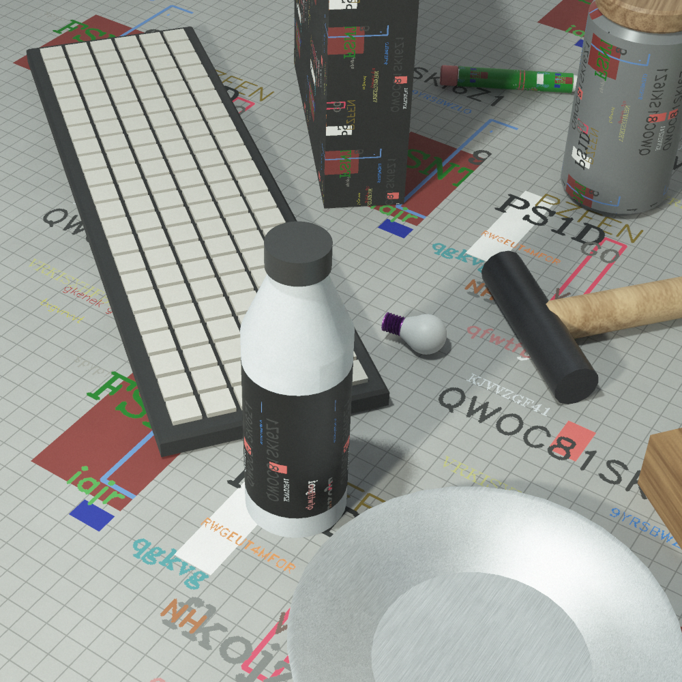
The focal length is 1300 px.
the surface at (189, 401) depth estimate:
0.706 m
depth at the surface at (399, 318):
0.763 m
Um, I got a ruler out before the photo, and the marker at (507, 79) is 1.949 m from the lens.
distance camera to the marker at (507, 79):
1.949 m
